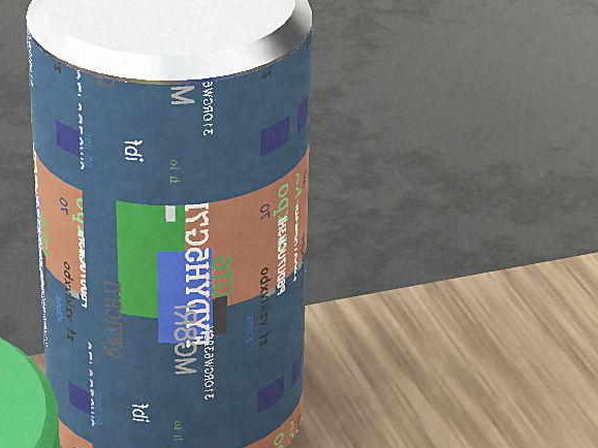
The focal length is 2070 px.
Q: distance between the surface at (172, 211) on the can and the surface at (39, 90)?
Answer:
~4.1 centimeters.
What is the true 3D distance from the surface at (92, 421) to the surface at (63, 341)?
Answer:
~2.2 centimeters.
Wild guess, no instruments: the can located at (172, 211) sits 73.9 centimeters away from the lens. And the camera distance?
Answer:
~46.9 centimeters.
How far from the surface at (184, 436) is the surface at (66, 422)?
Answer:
~3.3 centimeters.
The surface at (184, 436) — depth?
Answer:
~50.3 centimeters.
